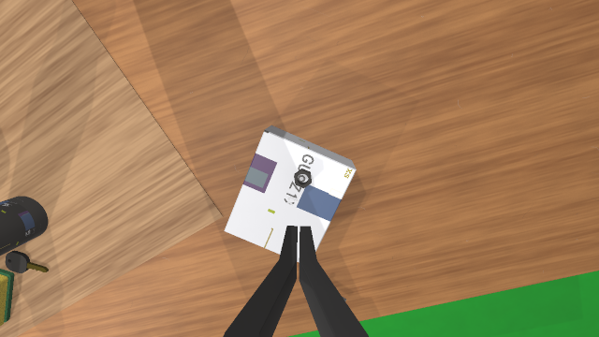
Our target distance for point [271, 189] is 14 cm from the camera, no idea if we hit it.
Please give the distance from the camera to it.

25 cm.

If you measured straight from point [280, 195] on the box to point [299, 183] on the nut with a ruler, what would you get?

2 cm.

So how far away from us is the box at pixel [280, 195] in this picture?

25 cm.

